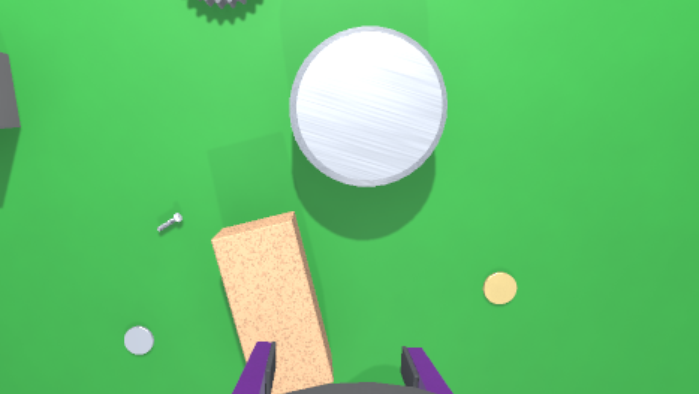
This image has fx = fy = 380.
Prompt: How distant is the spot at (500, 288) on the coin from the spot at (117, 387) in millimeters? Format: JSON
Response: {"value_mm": 264}

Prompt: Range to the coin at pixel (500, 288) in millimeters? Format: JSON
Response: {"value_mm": 259}

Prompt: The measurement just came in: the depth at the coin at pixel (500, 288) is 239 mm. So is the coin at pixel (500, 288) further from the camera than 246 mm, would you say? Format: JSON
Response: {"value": false}

